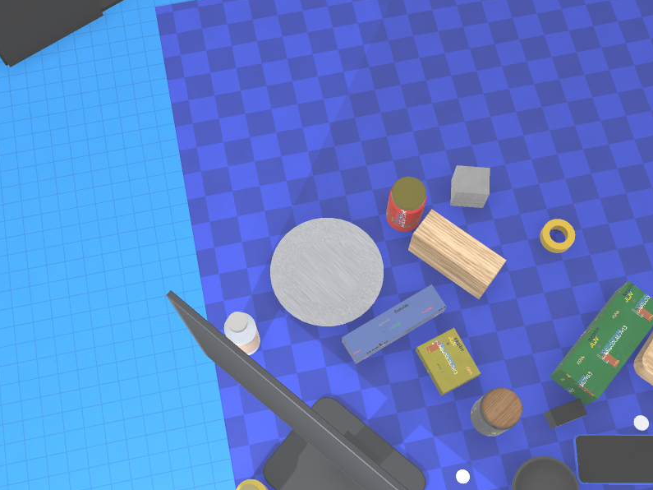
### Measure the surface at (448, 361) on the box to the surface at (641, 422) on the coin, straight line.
Close to 0.33 meters.

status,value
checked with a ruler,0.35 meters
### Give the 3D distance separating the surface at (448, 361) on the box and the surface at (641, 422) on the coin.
You said it's 0.35 meters.

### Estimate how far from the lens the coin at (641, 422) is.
Depth: 1.46 meters.

